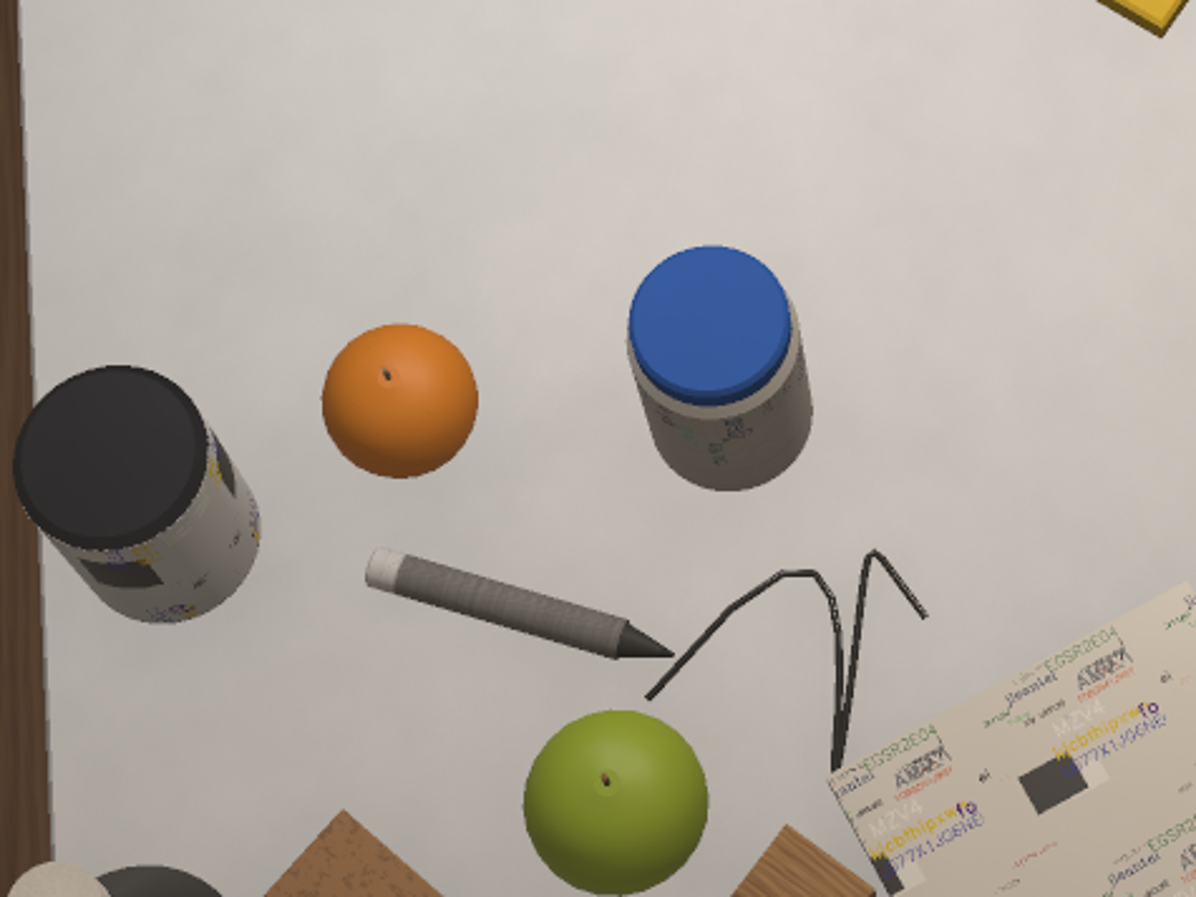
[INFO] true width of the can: 0.07 metres
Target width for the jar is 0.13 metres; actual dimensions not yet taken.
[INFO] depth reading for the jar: 1.38 metres
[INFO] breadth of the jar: 0.06 metres
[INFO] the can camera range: 1.37 metres
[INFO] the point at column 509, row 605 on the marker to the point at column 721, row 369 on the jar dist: 0.15 metres
